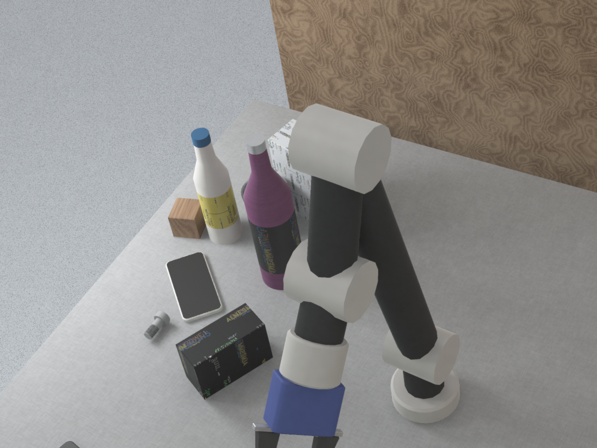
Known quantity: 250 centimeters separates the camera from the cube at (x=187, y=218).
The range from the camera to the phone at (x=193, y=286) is 243 centimeters.
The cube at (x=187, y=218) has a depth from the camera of 250 centimeters.
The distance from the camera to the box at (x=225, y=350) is 218 centimeters.
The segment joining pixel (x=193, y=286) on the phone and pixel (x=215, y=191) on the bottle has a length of 21 centimeters.
